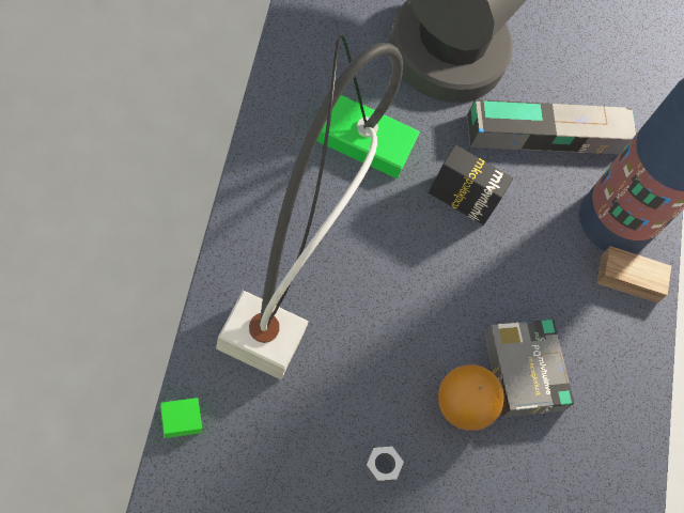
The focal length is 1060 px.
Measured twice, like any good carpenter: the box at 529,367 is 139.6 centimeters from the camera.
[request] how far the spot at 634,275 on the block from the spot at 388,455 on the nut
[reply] It comes to 44.3 centimeters.
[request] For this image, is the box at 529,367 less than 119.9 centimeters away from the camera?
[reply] no
